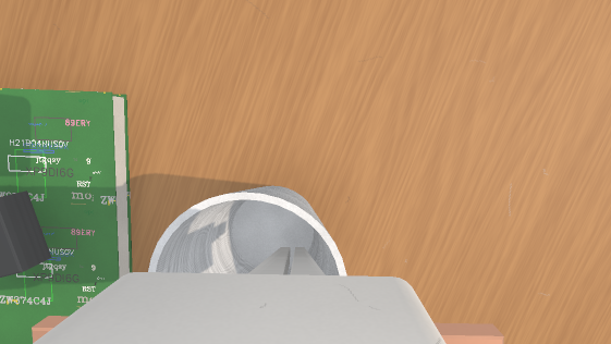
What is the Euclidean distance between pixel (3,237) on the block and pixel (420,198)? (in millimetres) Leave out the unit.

241

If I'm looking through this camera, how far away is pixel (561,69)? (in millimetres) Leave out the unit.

219

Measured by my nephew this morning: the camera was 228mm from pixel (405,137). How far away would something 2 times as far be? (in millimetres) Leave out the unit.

456

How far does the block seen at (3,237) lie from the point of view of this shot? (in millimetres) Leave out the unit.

203

